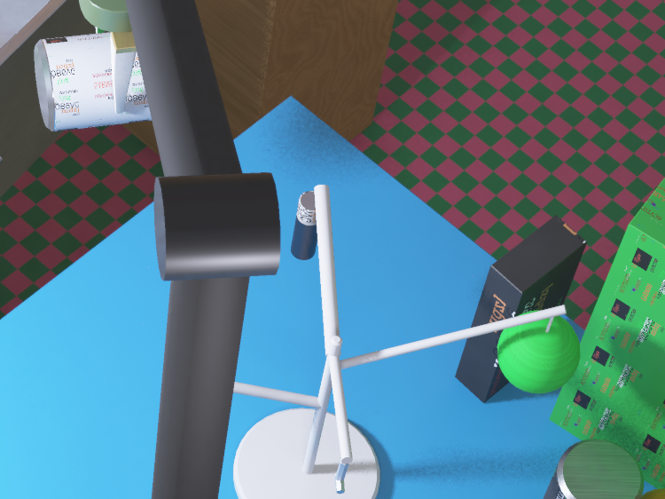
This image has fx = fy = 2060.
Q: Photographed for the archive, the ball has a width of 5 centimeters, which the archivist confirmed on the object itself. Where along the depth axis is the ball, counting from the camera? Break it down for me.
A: True span ≈ 5.0 cm (as stated)
Edges: (500, 367), (579, 347)
Apparent span = √((579 - 500)² + (367 - 347)²) = 81 px
Depth = focal length · true span / apparent span = 2060 · 5.0 / 81 = 127.2 cm
